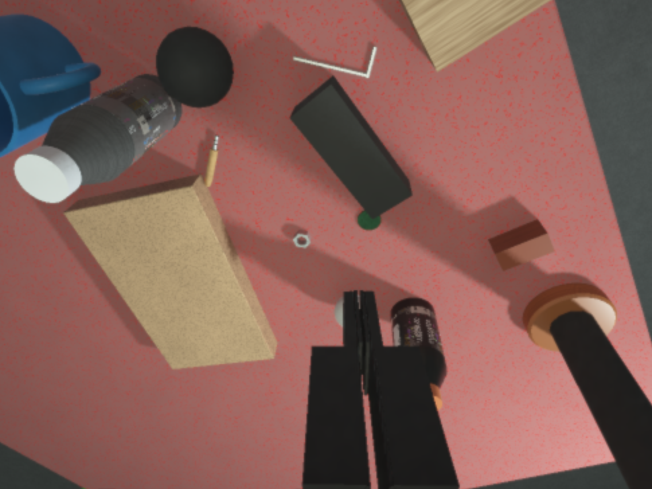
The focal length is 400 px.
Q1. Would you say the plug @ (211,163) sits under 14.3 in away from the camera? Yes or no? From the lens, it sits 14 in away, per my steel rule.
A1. yes

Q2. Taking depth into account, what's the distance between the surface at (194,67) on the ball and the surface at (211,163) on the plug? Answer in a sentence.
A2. It comes to 3.9 in.

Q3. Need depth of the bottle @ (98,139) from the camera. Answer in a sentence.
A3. The depth is 9.3 in.

